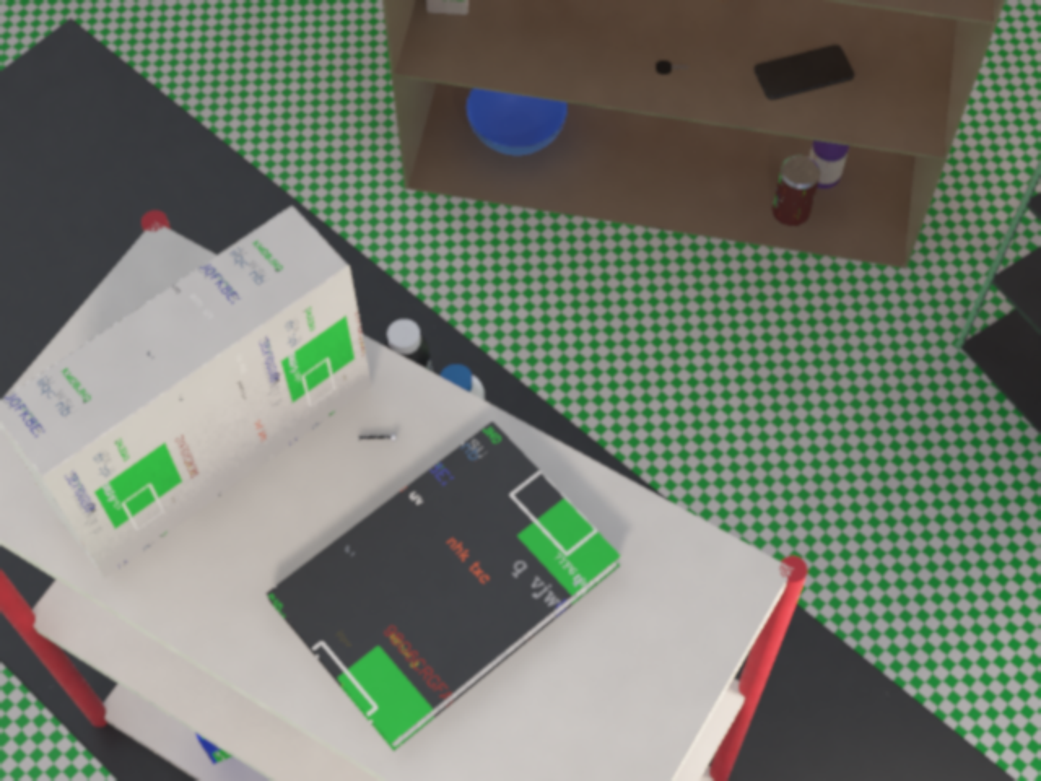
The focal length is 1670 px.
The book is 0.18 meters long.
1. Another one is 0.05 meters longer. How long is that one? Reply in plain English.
That would be 0.23 meters.
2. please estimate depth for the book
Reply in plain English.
The distance from the camera to the book is 1.011 meters.
